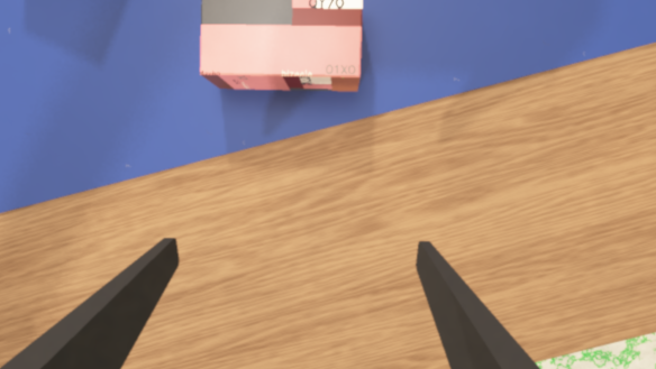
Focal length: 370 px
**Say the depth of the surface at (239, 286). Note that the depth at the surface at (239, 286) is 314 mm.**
314 mm

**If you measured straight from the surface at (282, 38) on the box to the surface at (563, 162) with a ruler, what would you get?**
approx. 240 mm

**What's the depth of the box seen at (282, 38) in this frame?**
approx. 262 mm

